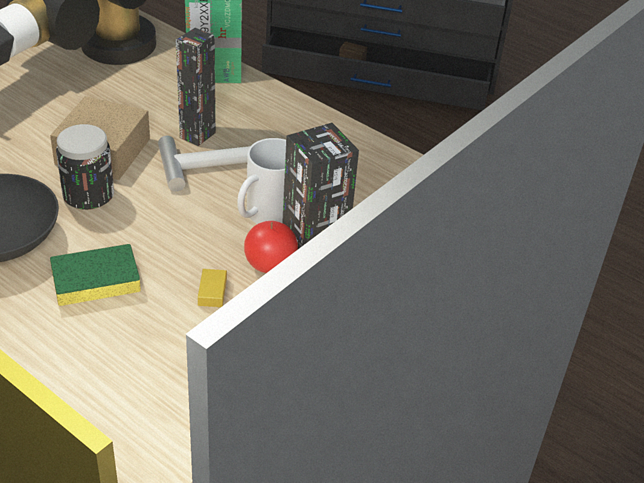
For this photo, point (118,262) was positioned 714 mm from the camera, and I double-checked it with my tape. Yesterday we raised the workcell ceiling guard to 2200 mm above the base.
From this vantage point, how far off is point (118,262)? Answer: The camera is 714 mm from point (118,262).
